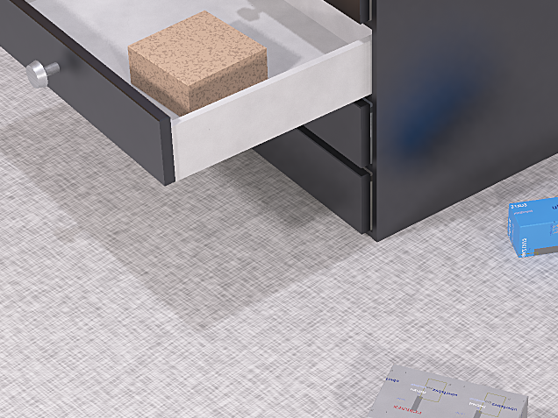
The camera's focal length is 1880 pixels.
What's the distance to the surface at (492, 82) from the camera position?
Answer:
About 6.3 ft
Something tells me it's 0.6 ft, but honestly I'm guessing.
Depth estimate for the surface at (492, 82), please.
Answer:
About 6.3 ft
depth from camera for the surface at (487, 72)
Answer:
About 6.2 ft
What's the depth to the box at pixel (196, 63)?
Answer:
About 5.9 ft
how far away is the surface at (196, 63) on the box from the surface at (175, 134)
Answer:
About 0.4 ft
